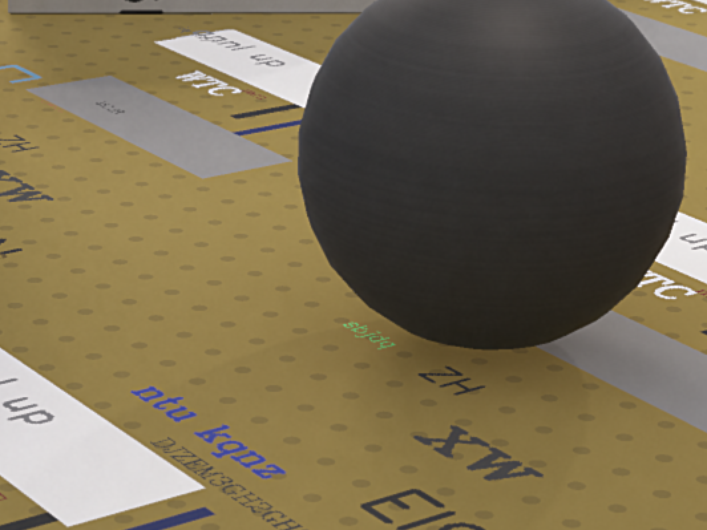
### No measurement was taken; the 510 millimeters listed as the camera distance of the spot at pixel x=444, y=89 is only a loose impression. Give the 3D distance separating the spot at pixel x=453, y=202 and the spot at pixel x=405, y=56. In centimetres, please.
2.6cm

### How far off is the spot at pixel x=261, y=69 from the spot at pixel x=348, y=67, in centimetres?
18.6cm

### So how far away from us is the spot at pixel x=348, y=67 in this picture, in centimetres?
39.8cm

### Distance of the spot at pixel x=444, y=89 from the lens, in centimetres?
38.5cm

